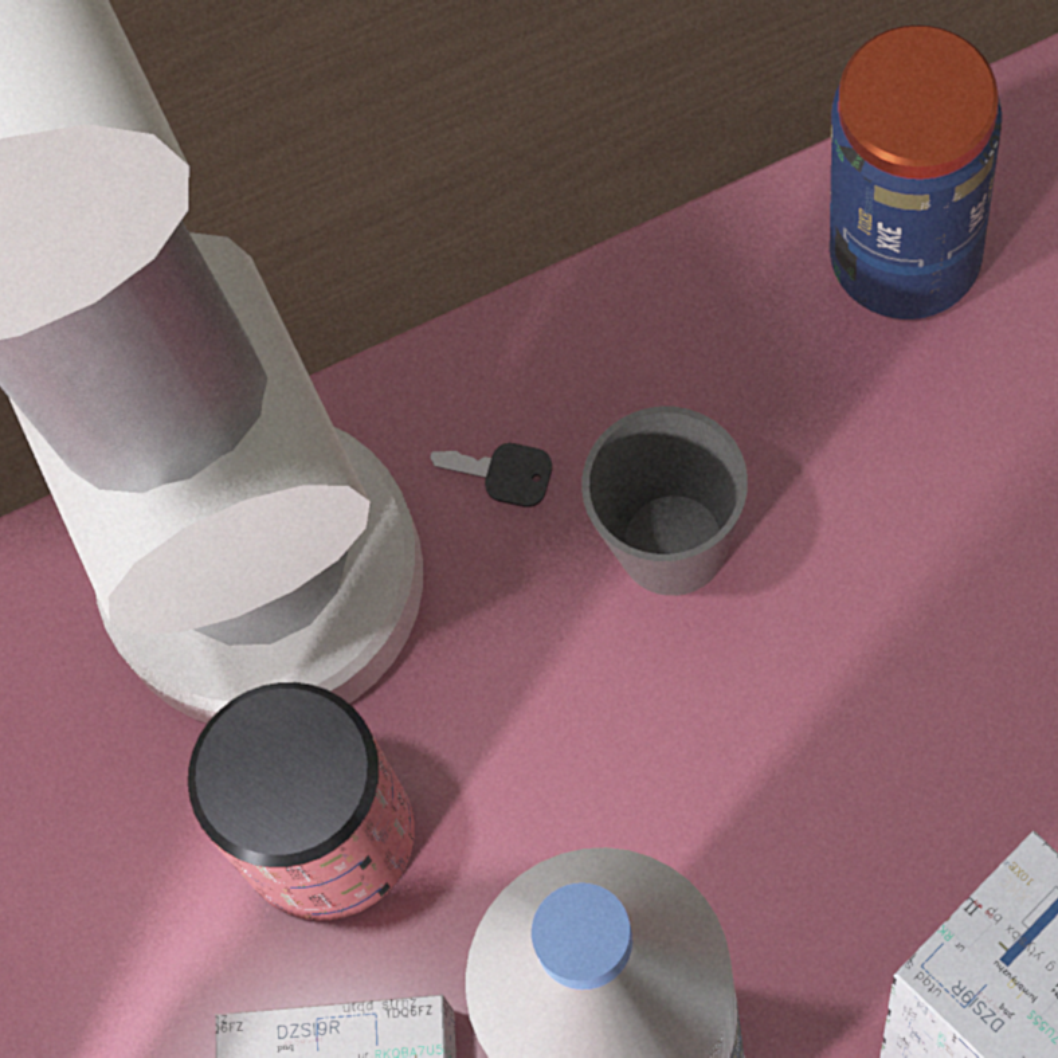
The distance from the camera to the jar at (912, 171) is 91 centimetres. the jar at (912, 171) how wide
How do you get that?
Distance ≈ 91.0 cm (given)
Edge pixels: (832, 170), (994, 173)
Size in pixels = √((994 - 832)² + (173 - 170)²) = 162 px
Focal length ≈ 2750 px
Physical size = distance · size in pixels / focal length = 91.0 · 162 / 2750 = 5.4 cm
